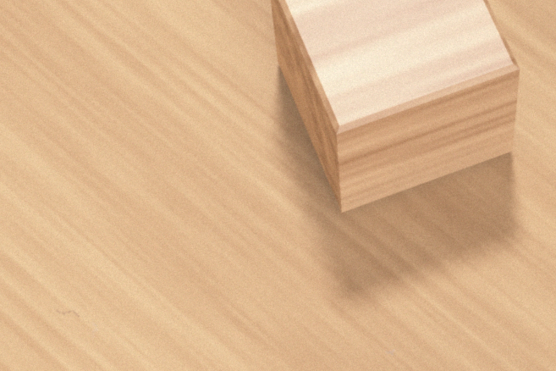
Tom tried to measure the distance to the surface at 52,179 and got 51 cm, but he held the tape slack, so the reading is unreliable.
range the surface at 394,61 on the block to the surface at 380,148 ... 2 cm
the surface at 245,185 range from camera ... 52 cm
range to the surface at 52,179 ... 53 cm
